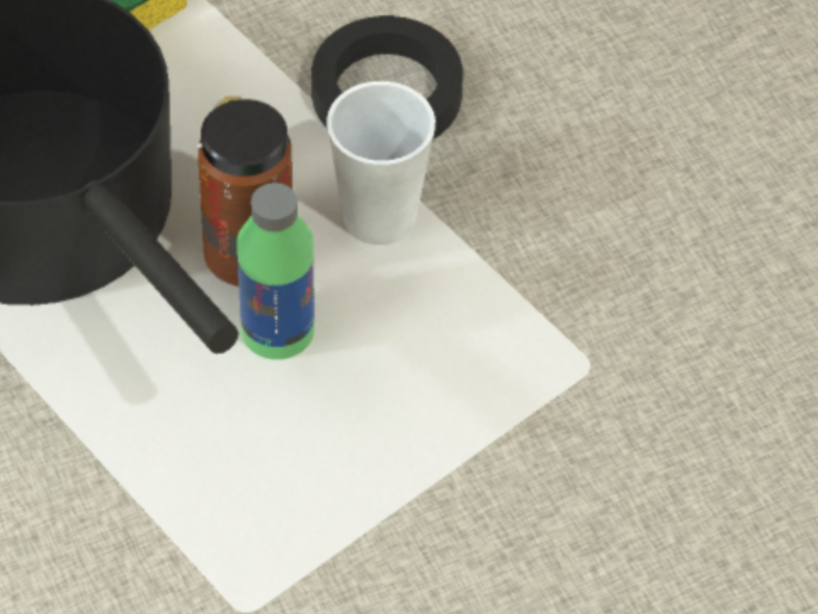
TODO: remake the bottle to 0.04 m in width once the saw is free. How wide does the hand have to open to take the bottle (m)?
0.05 m

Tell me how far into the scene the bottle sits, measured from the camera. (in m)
1.94 m

